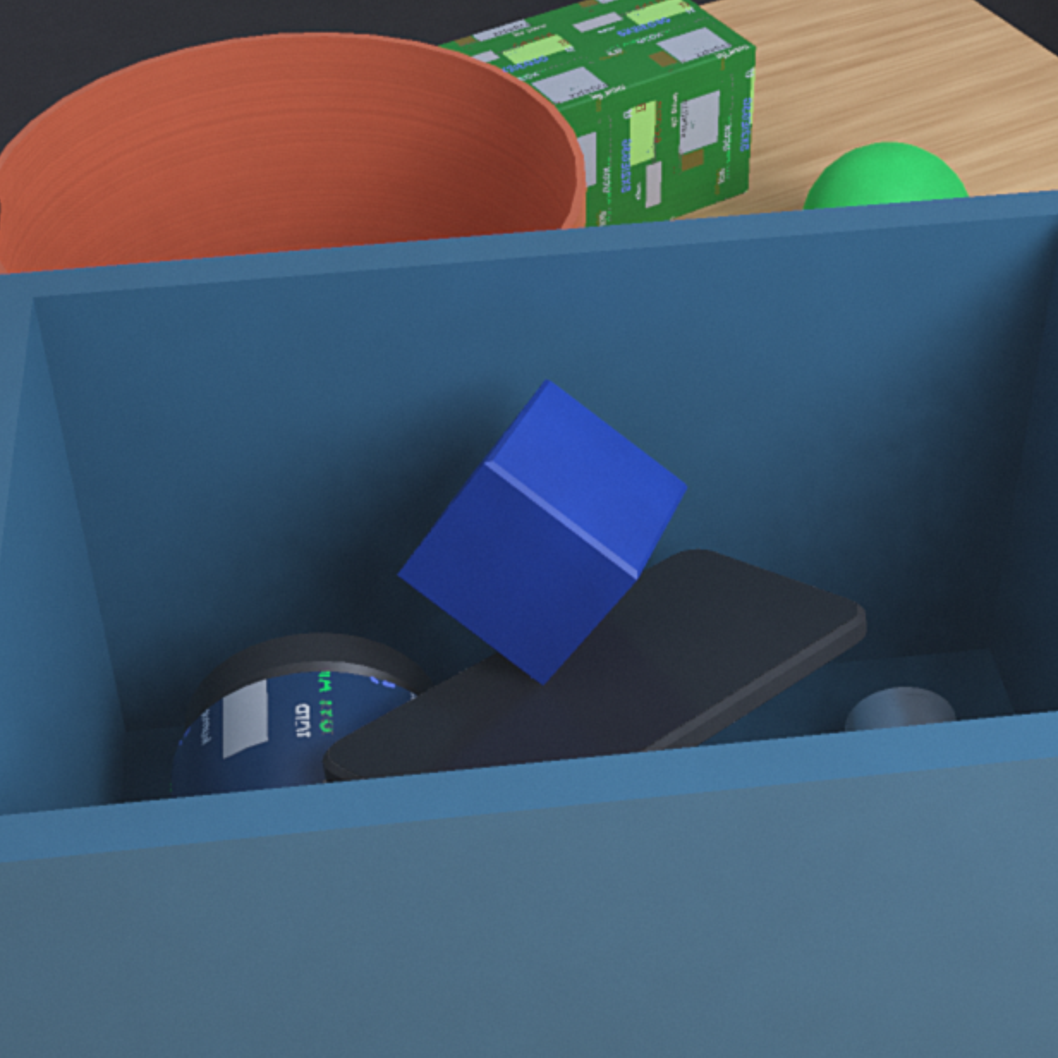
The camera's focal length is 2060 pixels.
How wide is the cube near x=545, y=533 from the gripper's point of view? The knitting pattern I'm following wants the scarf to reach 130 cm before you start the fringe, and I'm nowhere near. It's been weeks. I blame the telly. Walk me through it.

Depth ≈ 51.4 cm
Endpoints: (471, 476), (624, 593)
Apparent size = √((624 - 471)² + (593 - 476)²) = 193 px
Actual size = depth · apparent size / focal length = 51.4 · 193 / 2060 = 4.8 cm
